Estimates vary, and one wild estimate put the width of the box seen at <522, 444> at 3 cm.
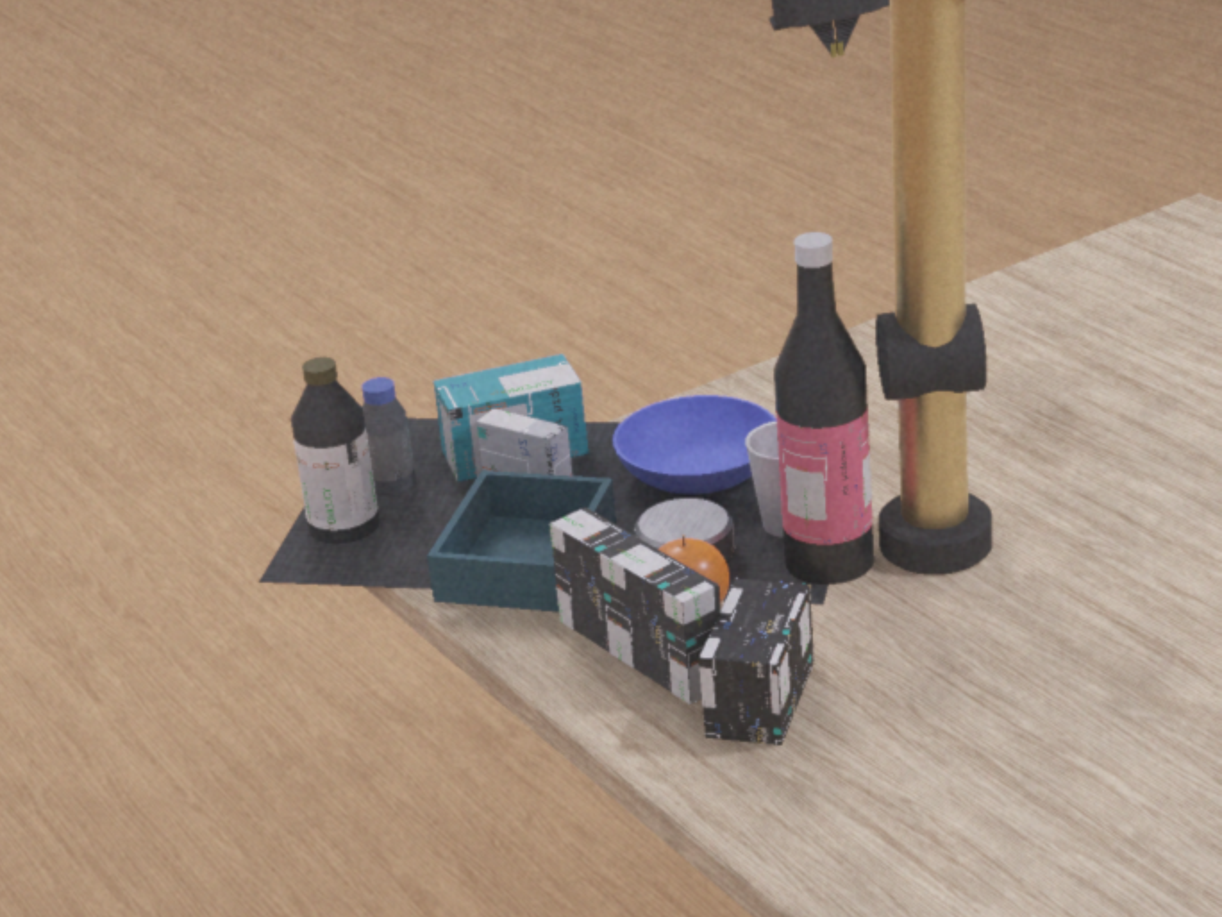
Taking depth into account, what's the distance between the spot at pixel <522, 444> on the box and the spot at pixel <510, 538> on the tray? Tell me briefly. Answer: 9 cm or so.
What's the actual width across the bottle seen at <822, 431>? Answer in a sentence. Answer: I'd estimate 7 cm.
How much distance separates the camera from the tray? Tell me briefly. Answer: Somewhere near 230 cm.
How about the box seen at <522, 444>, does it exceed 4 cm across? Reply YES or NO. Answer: YES
